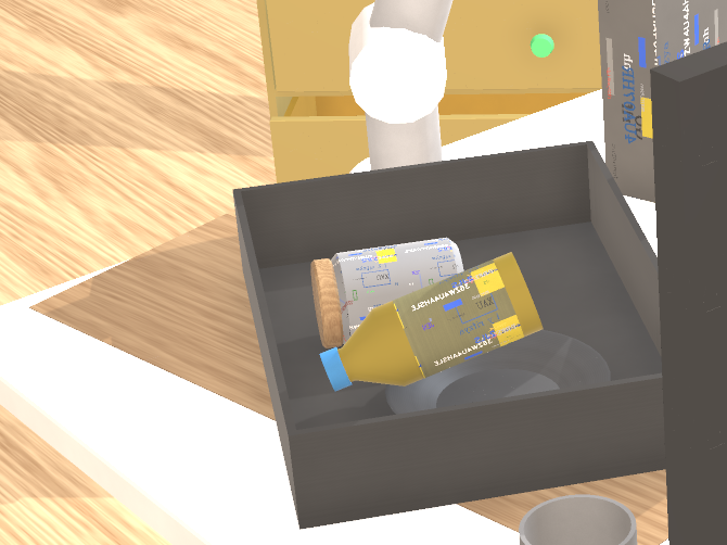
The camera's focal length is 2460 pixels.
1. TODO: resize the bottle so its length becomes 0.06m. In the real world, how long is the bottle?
0.16m, roughly.
